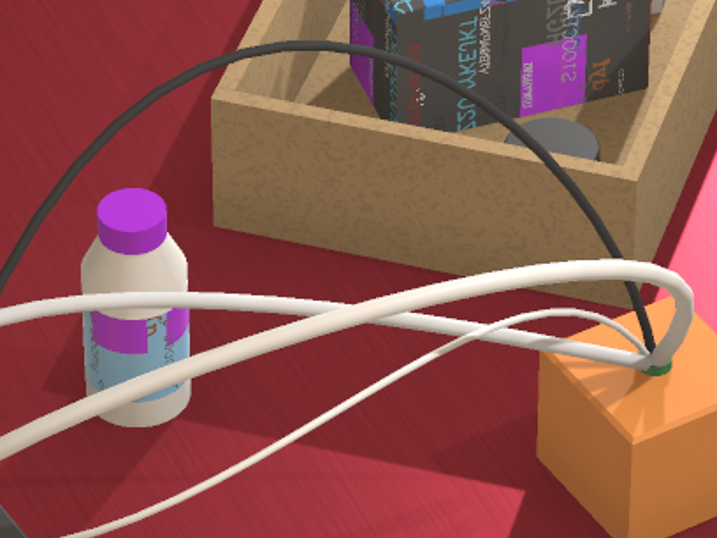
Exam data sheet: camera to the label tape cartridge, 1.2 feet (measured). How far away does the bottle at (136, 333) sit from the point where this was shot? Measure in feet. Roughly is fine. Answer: approximately 8 feet
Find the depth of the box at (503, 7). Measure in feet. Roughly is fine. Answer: approximately 8 feet
